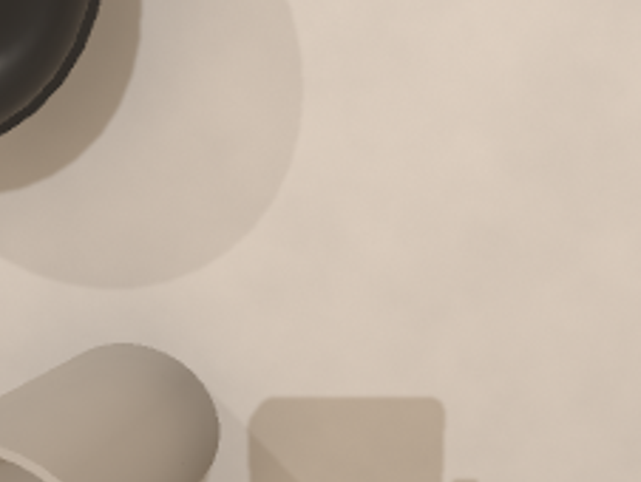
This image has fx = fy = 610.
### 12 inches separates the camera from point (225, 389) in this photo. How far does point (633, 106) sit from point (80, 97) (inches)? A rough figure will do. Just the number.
9

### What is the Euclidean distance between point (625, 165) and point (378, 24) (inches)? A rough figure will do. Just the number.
5

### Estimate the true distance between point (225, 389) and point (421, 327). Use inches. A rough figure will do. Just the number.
4

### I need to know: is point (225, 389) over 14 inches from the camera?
No.

